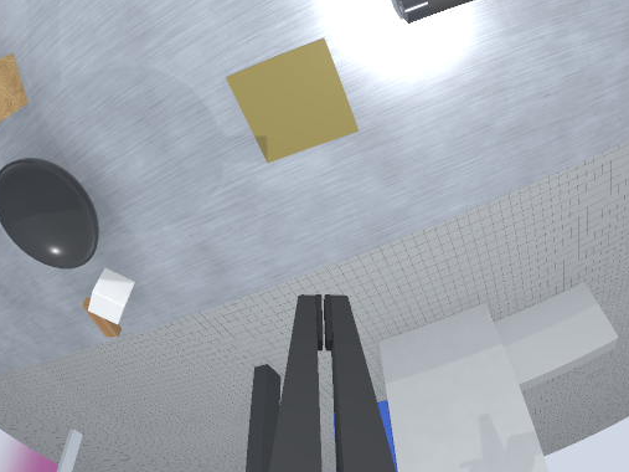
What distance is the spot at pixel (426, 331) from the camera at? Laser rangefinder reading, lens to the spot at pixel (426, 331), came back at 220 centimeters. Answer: 220 centimeters
